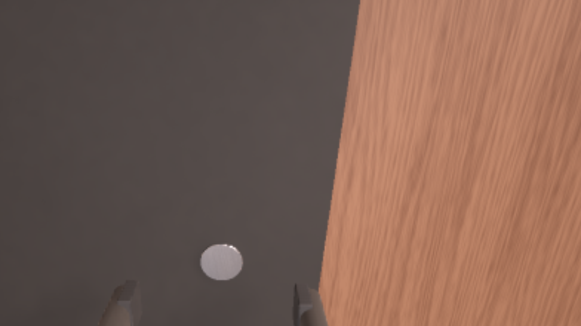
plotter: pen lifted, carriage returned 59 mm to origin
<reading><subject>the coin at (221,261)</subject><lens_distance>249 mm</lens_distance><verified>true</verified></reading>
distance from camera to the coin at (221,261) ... 249 mm.
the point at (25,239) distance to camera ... 233 mm.
